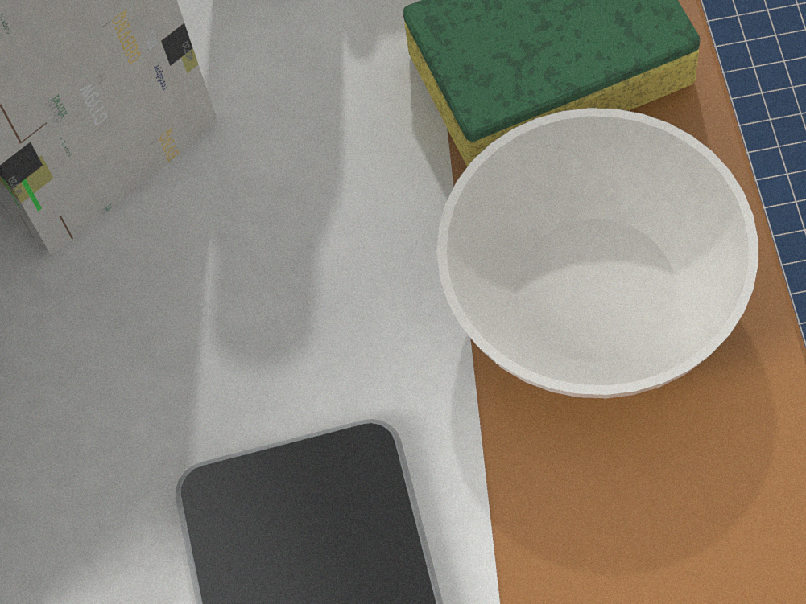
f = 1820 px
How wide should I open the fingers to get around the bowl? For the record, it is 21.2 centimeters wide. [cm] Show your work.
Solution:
True span = 21.2 cm (given)
There's nothing to calculate: the width is 21.2 cm.
